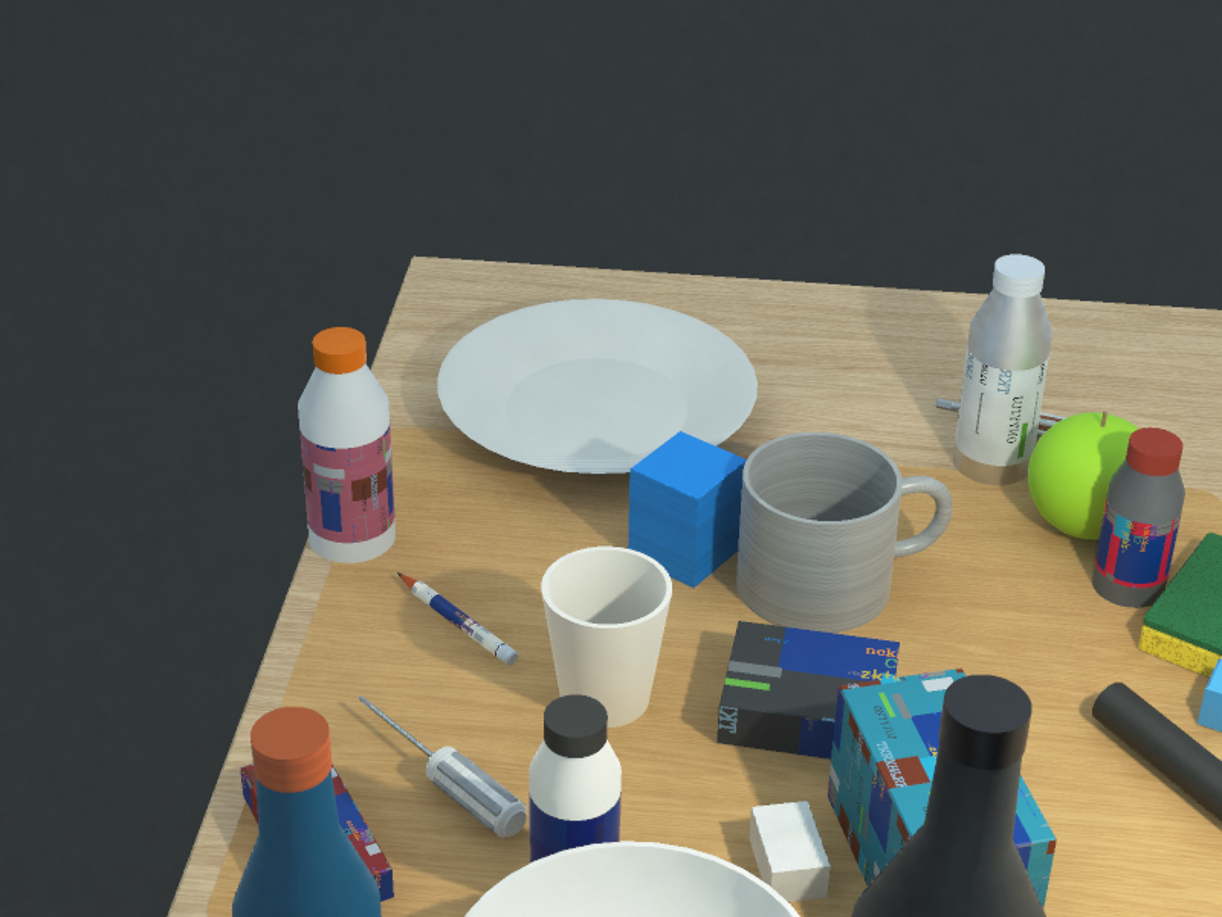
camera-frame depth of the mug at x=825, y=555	47.1 in
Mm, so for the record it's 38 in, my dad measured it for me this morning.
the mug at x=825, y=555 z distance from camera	38 in
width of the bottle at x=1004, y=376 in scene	1.6 in
